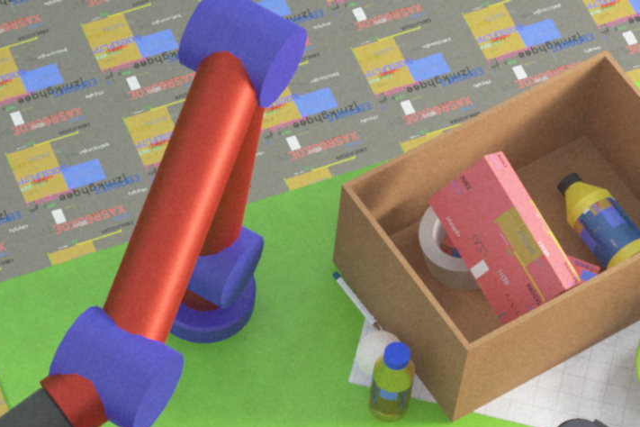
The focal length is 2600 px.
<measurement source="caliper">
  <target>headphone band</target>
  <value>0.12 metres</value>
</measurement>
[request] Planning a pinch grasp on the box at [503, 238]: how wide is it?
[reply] approx. 0.1 metres
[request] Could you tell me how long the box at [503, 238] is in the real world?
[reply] approx. 0.18 metres
